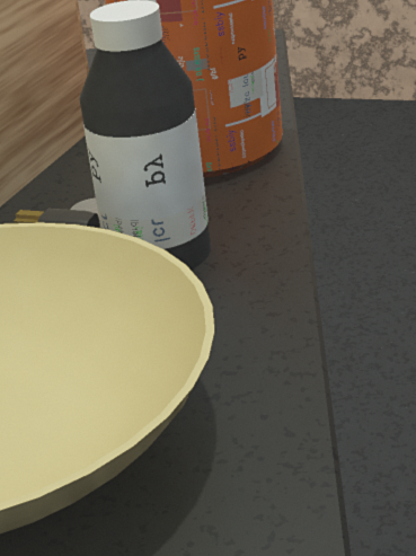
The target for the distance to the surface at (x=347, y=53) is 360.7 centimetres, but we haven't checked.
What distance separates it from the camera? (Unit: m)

2.859 m.

